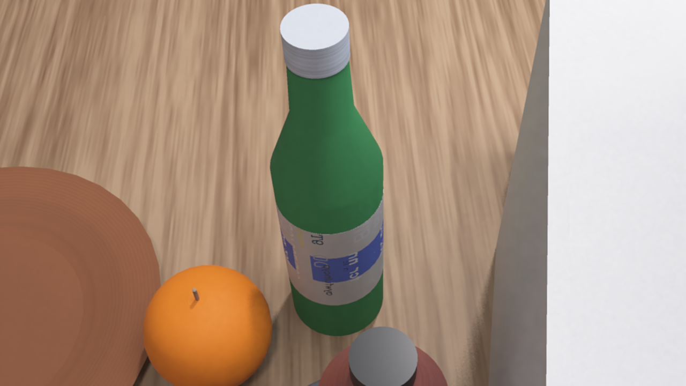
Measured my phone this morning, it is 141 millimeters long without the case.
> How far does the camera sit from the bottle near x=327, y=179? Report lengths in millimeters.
Roughly 393 millimeters.
